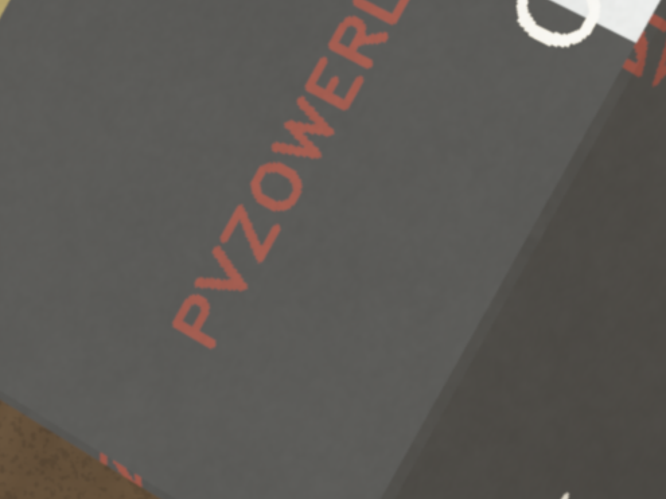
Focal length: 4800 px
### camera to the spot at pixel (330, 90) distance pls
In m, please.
0.446

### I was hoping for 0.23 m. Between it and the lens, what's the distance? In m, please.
0.446

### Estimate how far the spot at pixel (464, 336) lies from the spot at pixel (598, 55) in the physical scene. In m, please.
0.028

